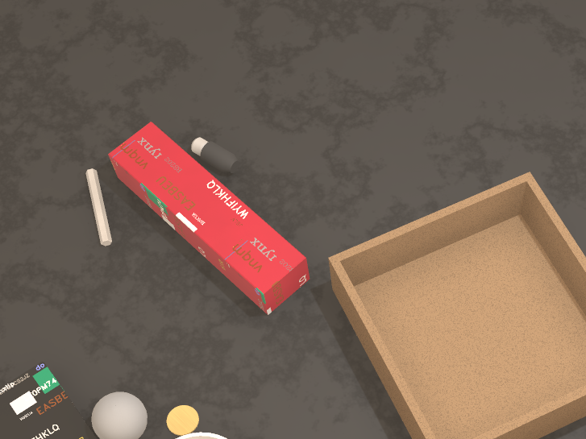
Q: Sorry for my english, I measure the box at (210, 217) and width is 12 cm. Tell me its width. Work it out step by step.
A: Physical span ≈ 12.0 cm (given)
There's nothing to calculate: the width is 12.0 cm.
